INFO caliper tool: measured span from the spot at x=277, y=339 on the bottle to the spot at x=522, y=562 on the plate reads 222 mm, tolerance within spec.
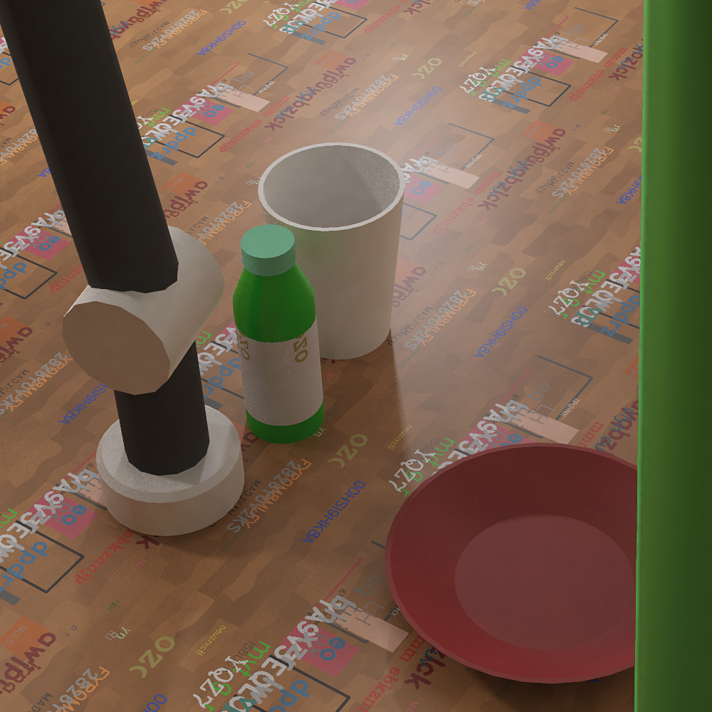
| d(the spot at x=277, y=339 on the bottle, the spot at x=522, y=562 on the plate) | 222 mm |
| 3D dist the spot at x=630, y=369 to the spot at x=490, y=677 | 302 mm |
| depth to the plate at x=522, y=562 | 1214 mm |
